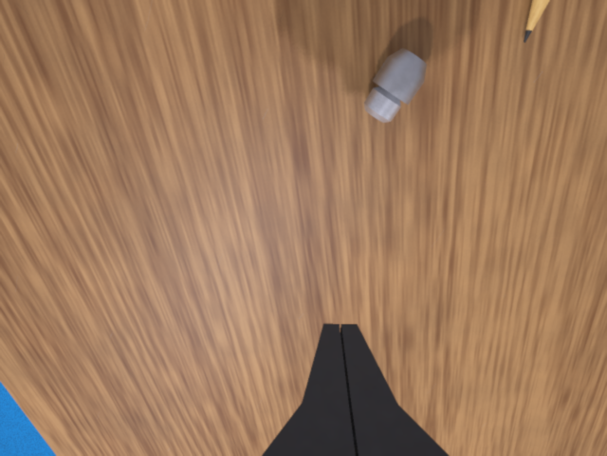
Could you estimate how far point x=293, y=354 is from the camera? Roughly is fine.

0.3 m

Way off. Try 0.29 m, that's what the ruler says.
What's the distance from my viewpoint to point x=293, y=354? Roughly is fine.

0.29 m

